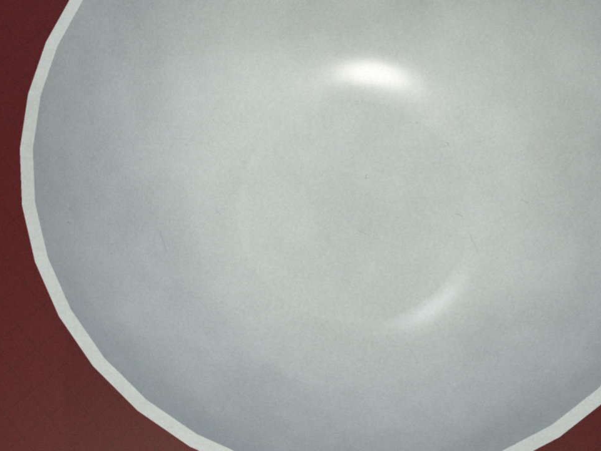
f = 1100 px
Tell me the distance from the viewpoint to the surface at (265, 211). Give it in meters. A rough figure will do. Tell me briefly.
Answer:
Depth: 0.31 m.
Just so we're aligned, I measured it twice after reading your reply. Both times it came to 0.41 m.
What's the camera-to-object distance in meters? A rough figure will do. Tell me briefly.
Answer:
0.41 m from the camera.
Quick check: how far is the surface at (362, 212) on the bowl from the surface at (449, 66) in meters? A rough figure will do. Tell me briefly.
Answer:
0.07 m
